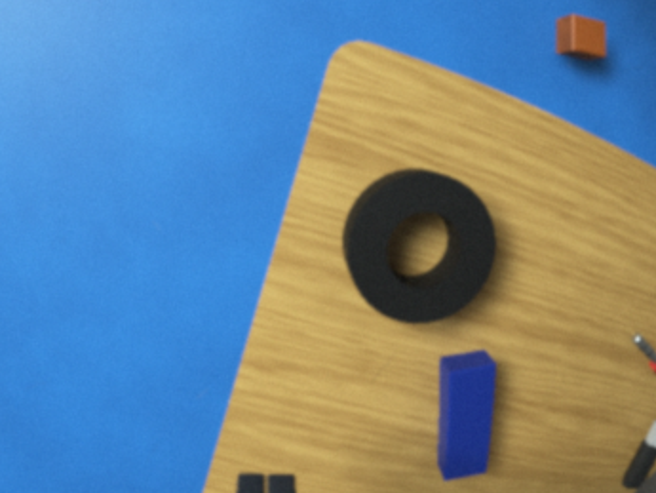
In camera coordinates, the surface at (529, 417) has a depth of 9.8 inches.
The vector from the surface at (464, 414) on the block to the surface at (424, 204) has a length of 4.1 inches.
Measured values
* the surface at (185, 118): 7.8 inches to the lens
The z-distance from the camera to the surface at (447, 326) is 9 inches.
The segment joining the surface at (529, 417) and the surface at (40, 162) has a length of 11 inches.
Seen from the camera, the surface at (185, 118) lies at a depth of 7.8 inches.
